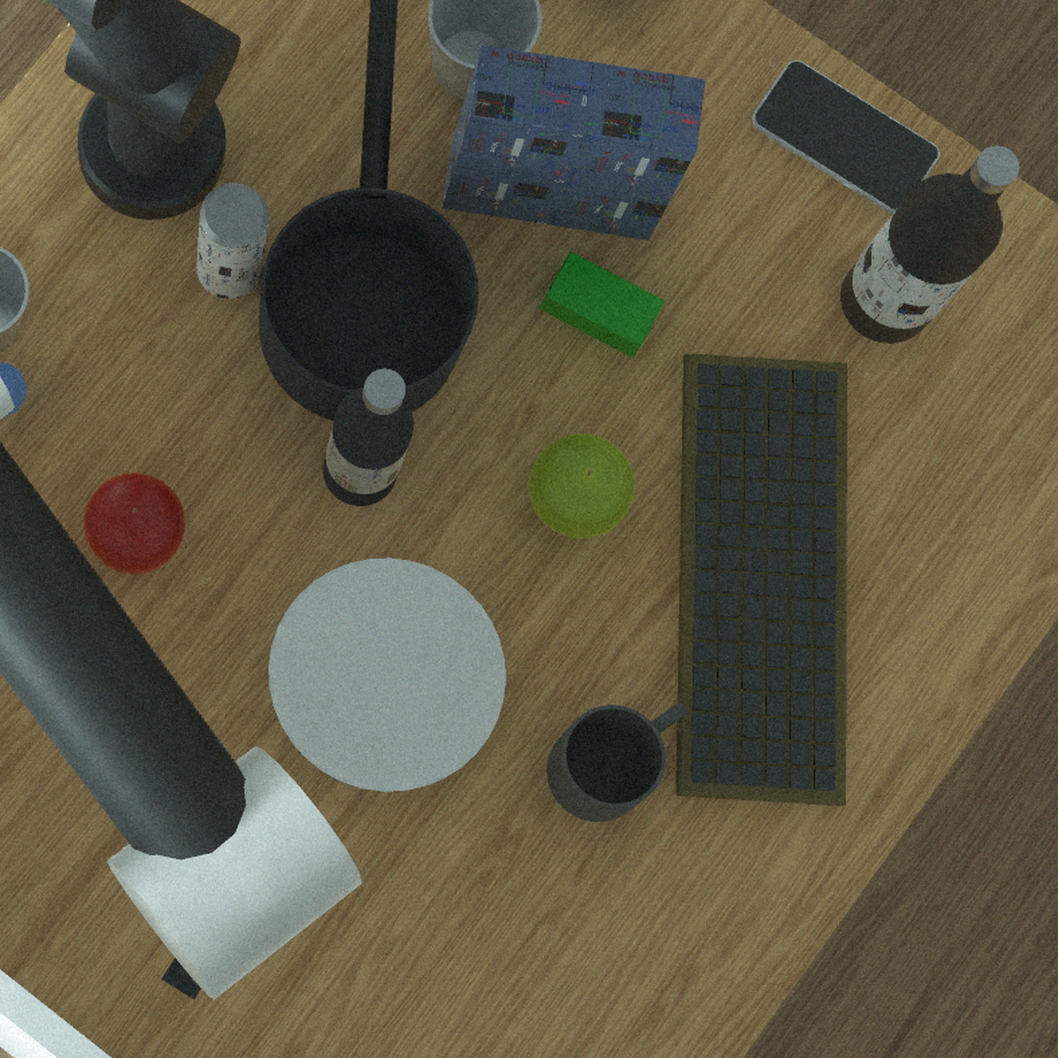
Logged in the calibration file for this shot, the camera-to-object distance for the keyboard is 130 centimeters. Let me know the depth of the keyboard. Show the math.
Depth = 130.0 cm (as stated)
No estimate is needed, so the answer is 130.0 cm.
